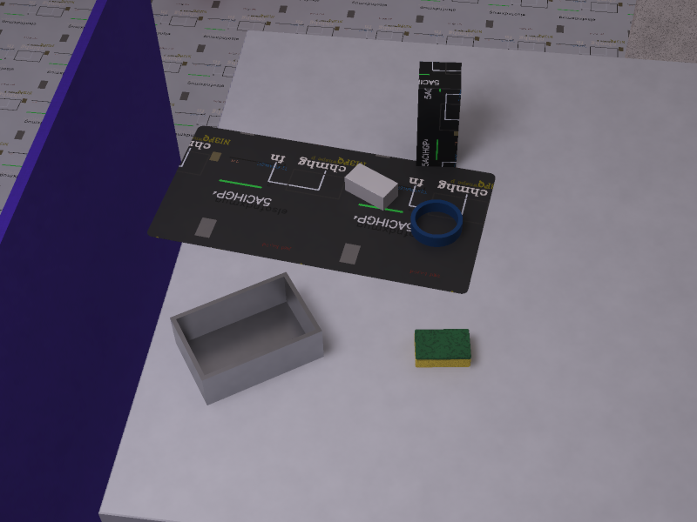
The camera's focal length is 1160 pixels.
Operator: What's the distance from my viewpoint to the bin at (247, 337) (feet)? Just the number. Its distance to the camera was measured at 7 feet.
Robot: 7
